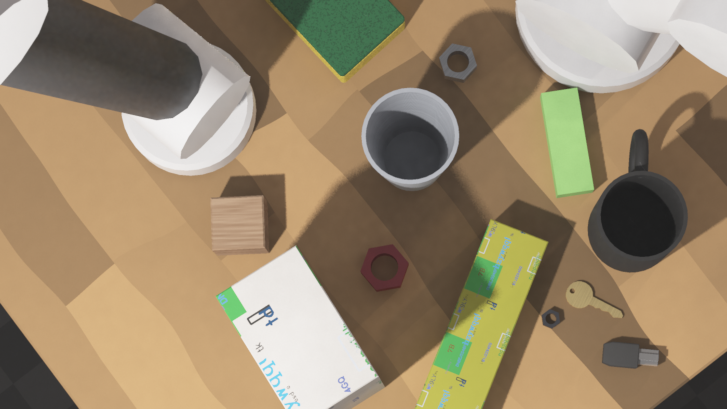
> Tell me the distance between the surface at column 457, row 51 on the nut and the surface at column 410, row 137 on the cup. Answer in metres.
0.08
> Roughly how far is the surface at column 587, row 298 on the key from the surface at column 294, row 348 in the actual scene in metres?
0.28
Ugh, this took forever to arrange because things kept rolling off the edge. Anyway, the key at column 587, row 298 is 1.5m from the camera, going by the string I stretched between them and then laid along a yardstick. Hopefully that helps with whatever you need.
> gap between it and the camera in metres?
1.5
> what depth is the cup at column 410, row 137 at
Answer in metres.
1.52
